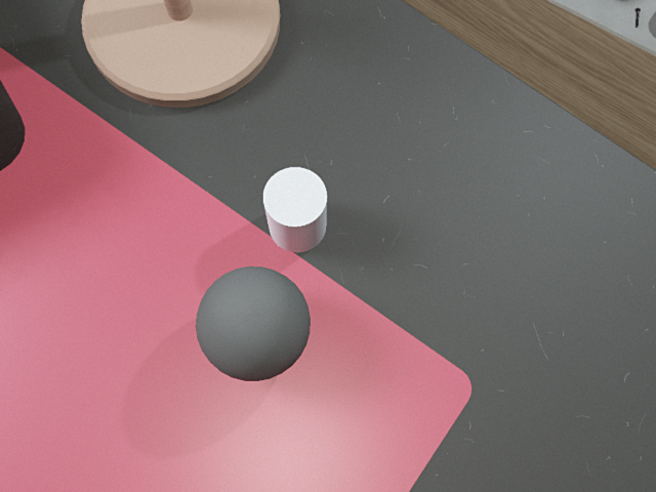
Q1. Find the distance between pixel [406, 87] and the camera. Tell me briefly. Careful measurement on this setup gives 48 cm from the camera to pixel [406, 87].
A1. Using the given value, 48 cm.

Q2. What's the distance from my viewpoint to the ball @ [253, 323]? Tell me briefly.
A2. Depth: 37 cm.

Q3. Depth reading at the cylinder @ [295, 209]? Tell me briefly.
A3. It's 40 cm away.

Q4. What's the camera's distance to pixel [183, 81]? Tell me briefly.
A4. That's 46 cm.

